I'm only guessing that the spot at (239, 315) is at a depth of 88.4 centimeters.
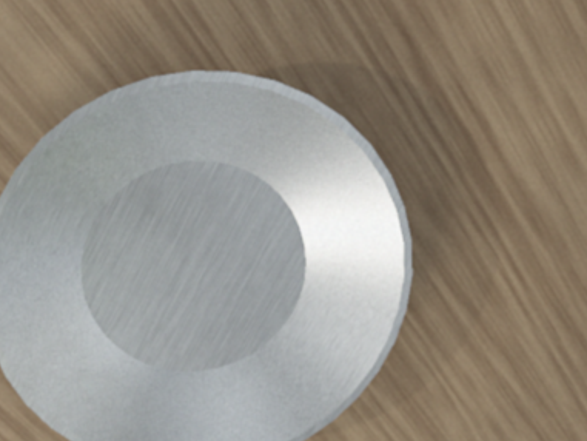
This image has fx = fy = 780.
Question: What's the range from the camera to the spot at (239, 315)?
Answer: 29 centimeters

